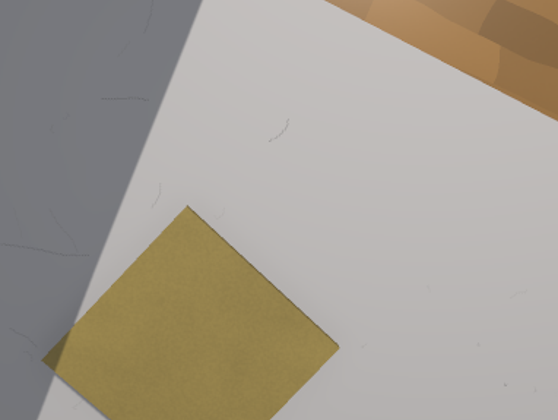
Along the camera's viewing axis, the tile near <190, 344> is 14.2 cm out.
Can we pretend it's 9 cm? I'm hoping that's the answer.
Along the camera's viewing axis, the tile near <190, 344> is 14.2 cm out.
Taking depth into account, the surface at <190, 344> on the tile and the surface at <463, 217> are 7.4 cm apart.
